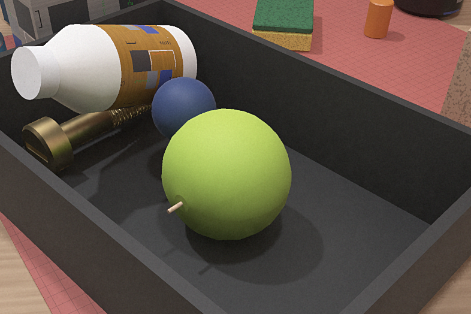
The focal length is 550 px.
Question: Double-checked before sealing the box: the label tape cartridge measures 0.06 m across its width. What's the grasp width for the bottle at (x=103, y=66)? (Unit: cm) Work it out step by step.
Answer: Depth: about 34.6 cm
Edges: (103, 24), (103, 111)
Size in the image = 111 - 24 = 87 px
Actual size = depth * size in the image / focal length = 34.6 * 87 / 550 = 5.5 cm
